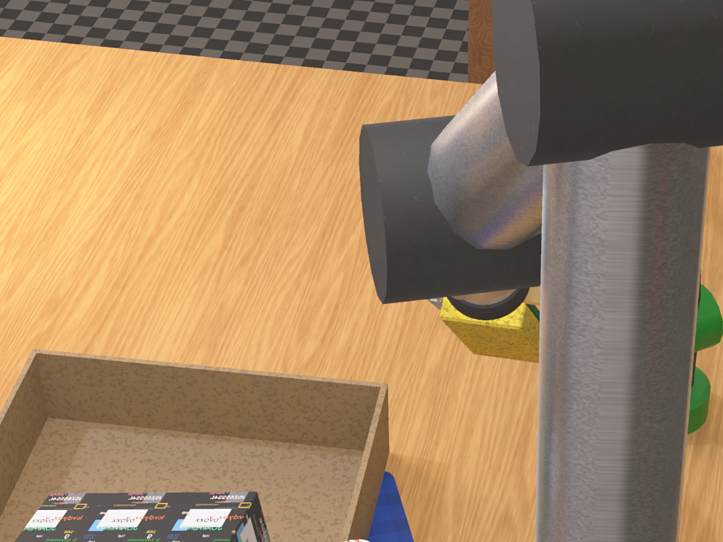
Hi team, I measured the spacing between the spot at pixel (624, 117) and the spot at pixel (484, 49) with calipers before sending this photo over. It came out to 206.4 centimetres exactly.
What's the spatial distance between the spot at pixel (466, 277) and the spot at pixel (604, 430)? roughly 12.9 centimetres
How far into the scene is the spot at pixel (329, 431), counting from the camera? roughly 133.7 centimetres
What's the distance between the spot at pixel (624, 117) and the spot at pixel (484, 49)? 206.4 centimetres
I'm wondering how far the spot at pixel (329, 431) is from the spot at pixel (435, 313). roughly 18.6 centimetres
